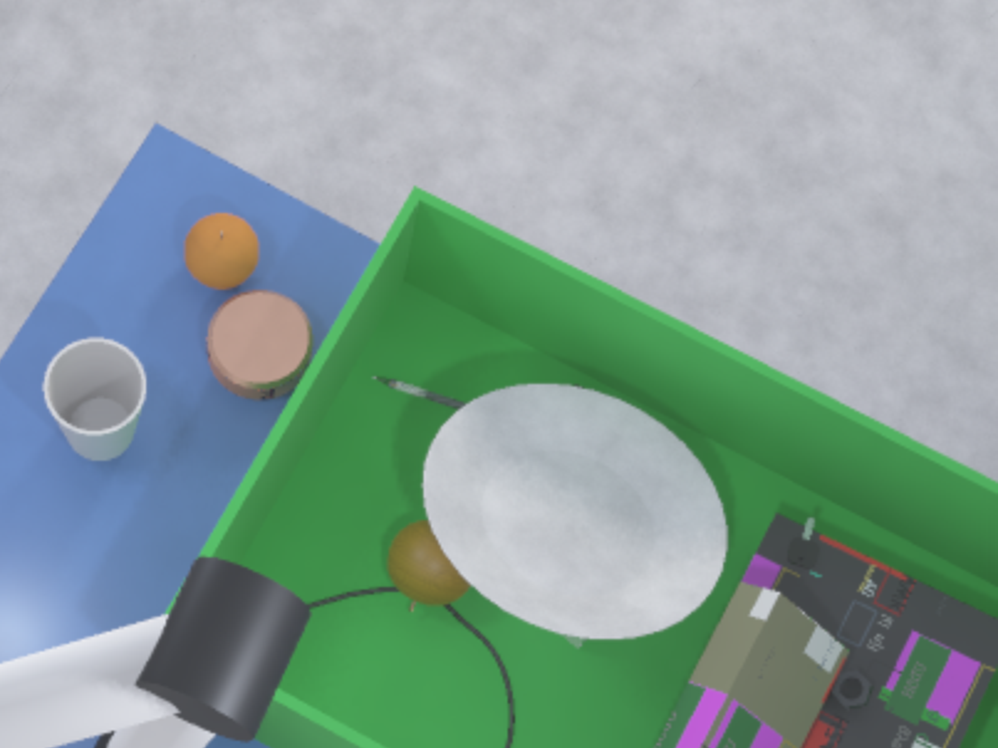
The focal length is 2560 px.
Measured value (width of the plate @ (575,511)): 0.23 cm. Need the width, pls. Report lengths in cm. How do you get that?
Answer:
0.23 cm can't be right, so I'll go by the picture.
Distance ~ 189.8 cm
Endpoints: (433, 441), (715, 581)
Apparent size = sqrt((715 - 433)**2 + (581 - 441)**2) = 315 px
Physical size = distance * apparent size / focal length = 189.8 * 315 / 2560 = 23.4 cm
